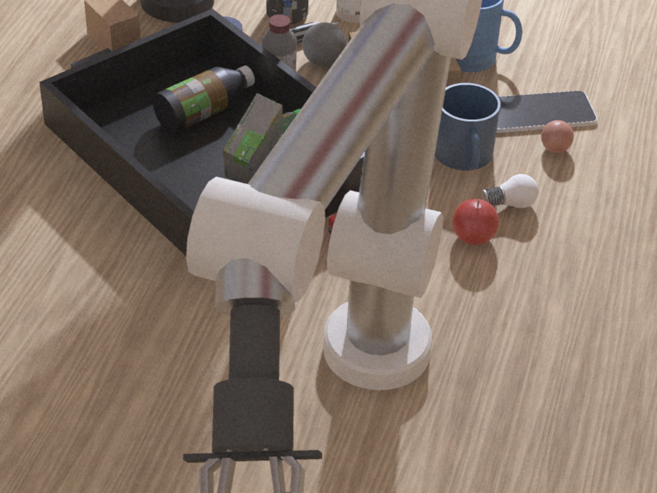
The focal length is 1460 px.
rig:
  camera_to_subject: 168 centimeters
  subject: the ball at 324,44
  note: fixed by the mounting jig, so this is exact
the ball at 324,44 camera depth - 168 centimeters
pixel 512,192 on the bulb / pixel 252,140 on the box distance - 28 centimeters
